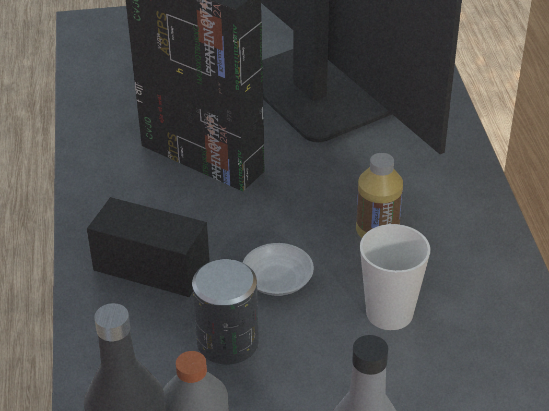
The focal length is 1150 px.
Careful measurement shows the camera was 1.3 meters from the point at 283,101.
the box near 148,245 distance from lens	1.1 meters
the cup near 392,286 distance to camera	1 meter
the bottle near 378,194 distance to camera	1.1 meters
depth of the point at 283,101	1.3 meters
